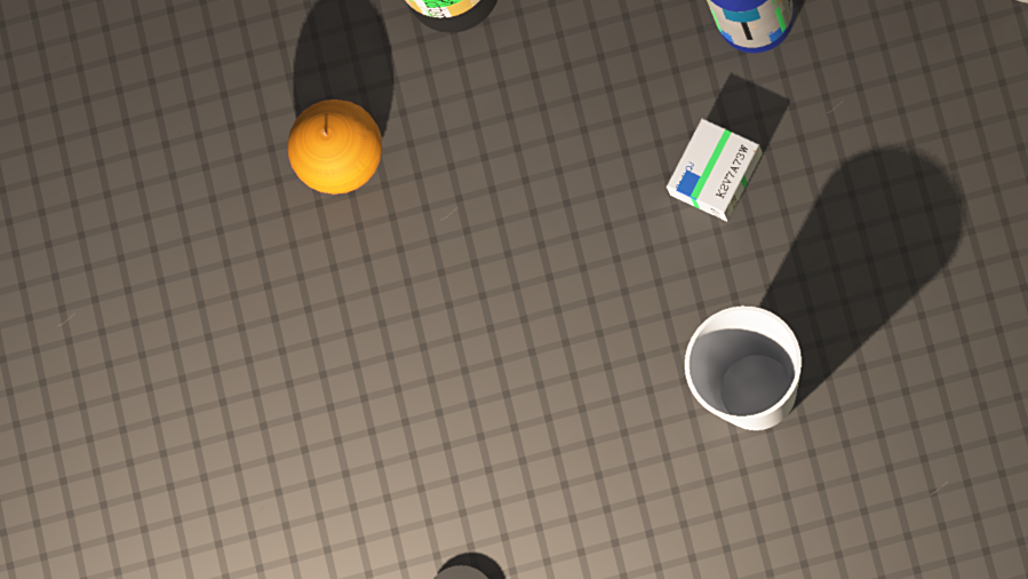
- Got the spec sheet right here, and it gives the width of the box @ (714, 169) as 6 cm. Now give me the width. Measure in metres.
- From what you told me, 0.06 meters.
